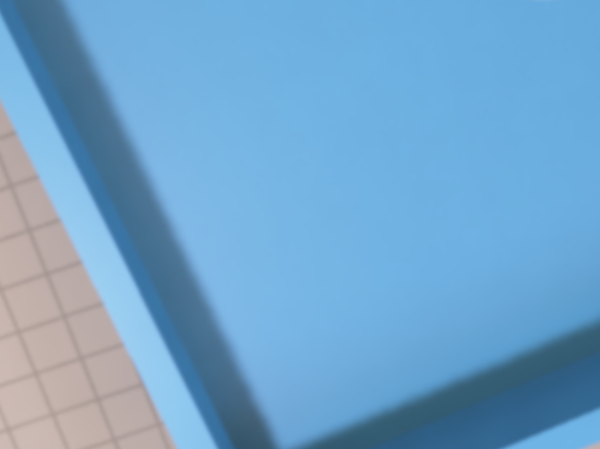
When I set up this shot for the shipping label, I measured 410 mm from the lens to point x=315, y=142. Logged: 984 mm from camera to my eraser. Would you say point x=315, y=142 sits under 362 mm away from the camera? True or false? false
